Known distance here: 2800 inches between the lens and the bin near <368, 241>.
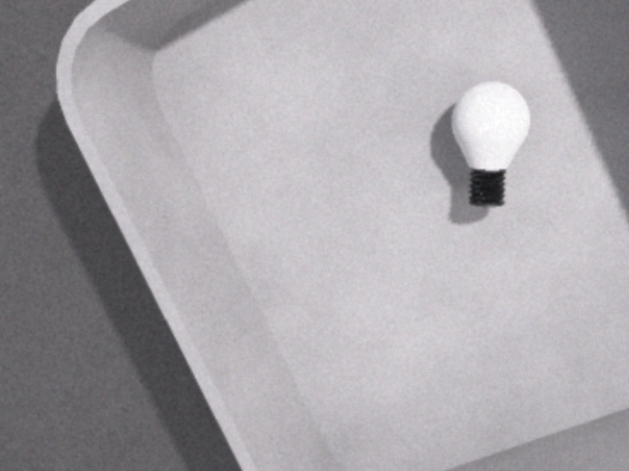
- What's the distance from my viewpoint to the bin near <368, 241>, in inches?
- 2800 inches can't be right. It looks like about 15.2 inches.
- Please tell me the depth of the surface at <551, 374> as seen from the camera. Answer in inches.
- 14.8 inches.
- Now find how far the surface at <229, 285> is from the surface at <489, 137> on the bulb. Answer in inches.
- 4.8 inches.
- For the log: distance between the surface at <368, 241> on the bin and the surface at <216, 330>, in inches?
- 2.9 inches.
